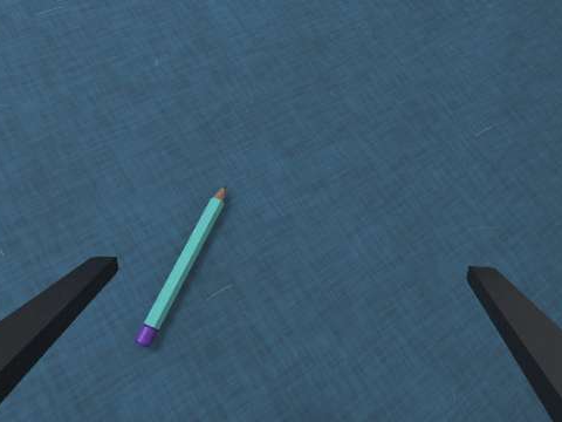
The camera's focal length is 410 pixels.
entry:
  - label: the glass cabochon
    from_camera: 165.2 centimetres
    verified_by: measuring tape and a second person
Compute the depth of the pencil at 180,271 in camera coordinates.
20.9 centimetres

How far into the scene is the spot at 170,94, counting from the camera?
25.1 centimetres

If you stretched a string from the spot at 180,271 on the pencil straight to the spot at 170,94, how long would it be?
11 centimetres

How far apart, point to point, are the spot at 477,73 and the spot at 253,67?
16.1 centimetres

